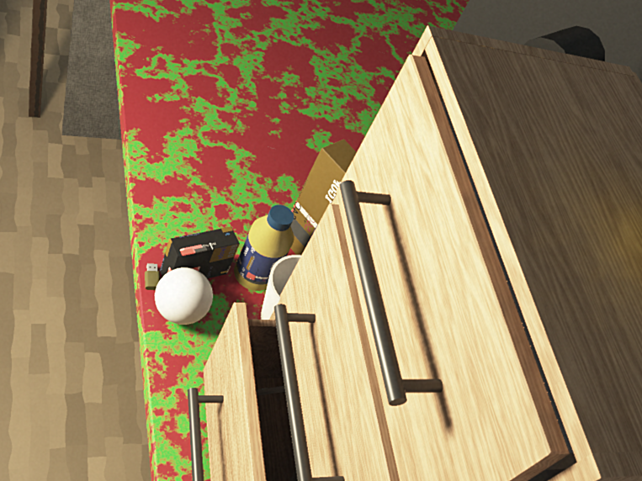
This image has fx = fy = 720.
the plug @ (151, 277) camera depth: 884 mm
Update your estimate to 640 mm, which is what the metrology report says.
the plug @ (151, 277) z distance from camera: 640 mm
